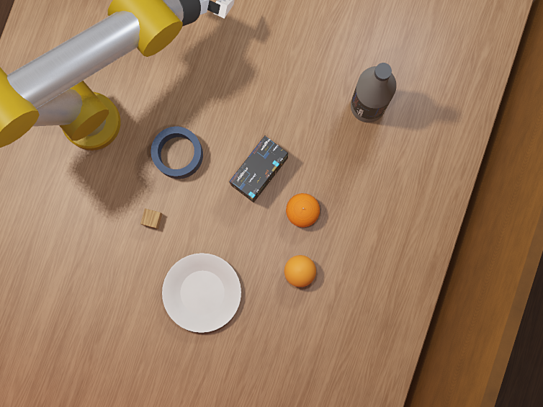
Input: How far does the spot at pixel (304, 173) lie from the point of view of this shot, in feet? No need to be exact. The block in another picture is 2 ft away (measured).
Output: 6 ft
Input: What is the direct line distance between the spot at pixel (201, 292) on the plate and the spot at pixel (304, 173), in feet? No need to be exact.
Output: 1 ft
